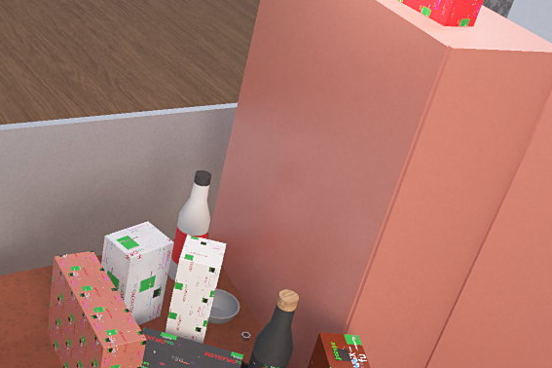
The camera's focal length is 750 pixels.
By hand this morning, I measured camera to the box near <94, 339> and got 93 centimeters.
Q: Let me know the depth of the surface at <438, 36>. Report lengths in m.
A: about 0.861 m
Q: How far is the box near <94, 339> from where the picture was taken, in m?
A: 0.93 m
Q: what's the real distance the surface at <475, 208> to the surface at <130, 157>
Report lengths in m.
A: about 0.714 m
